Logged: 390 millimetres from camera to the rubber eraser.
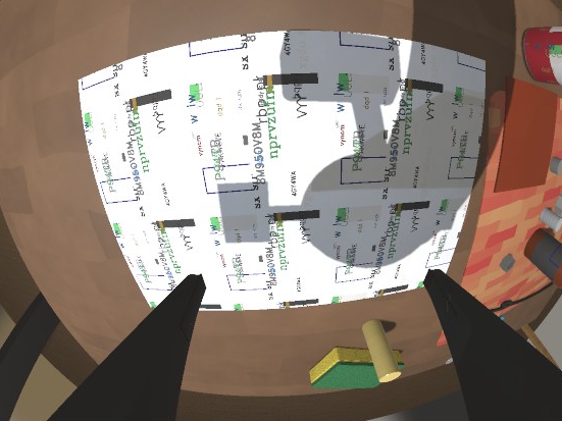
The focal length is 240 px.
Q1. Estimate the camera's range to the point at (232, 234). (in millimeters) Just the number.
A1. 169

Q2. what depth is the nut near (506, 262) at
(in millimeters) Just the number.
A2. 189

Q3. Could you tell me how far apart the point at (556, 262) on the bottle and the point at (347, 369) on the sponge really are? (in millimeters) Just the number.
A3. 278

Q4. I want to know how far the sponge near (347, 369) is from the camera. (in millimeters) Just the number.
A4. 223

